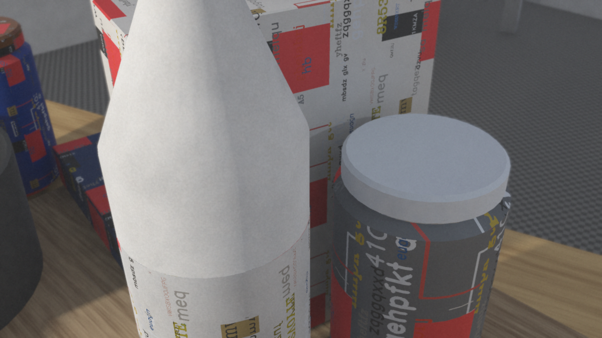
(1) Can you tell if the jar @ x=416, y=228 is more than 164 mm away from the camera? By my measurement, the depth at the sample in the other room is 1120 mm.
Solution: yes
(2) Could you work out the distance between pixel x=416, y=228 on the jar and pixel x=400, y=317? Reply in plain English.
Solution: About 51 mm.
